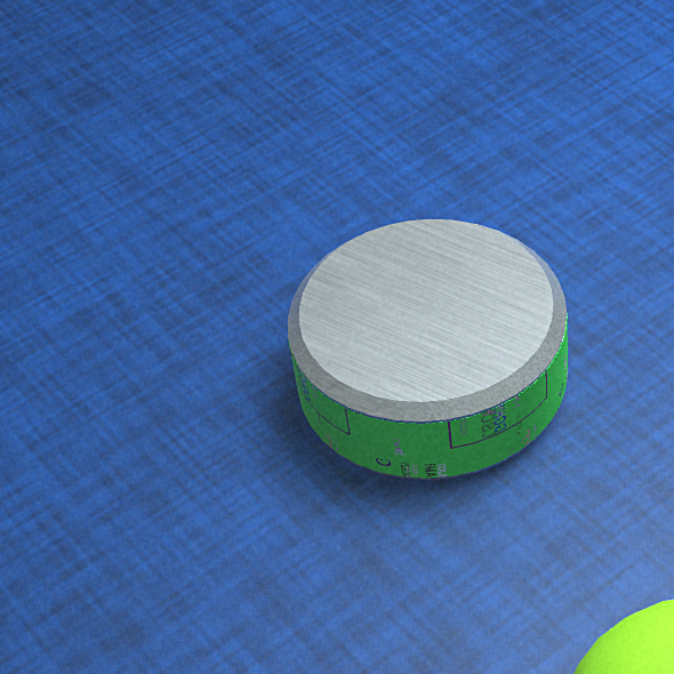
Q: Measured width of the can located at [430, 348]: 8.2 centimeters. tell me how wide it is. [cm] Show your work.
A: Real size ~ 8.2 cm (given)
There's nothing to calculate: the width is 8.2 cm.
